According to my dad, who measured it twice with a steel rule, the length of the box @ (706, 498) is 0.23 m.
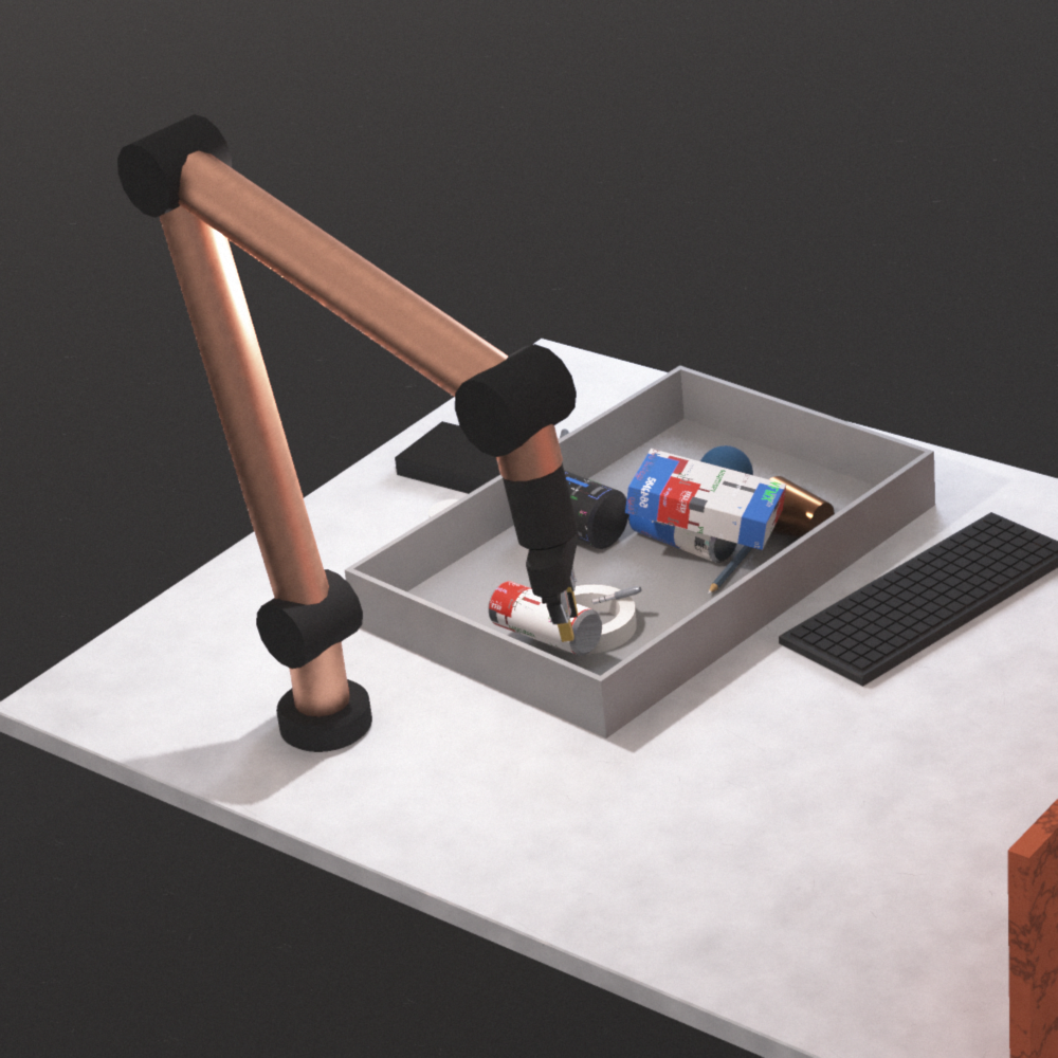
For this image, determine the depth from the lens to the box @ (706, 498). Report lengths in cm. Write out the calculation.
Physical size: about 23.0 cm (from the question)
Edges: (632, 479), (778, 518)
Size in the image = sqrt((778 - 632)^2 + (518 - 479)^2) = 151 px
Focal length: about 2880 px
Distance from the camera = focal length * physical size / size in the image = 2880 * 23.0 / 151 = 438.7 cm
